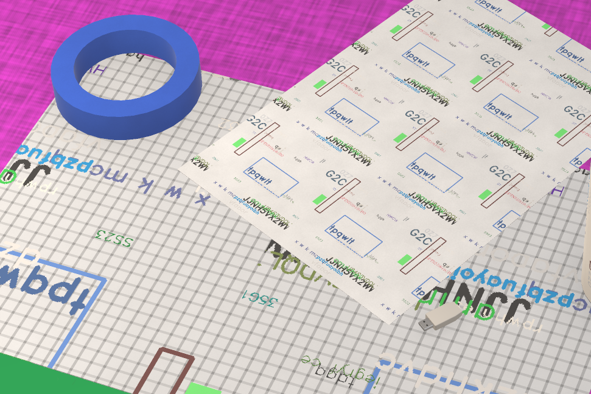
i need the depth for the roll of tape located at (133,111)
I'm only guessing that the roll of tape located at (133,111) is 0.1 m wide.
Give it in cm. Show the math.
Actual size: about 10.8 cm
Opposite edges: (54, 91), (200, 62)
Size in pixels = sqrt((200 - 54)^2 + (91 - 62)^2) = 149 px
Focal length: about 1950 px
Depth = focal length * actual size / size in pixels = 1950 * 10.8 / 149 = 141.3 cm
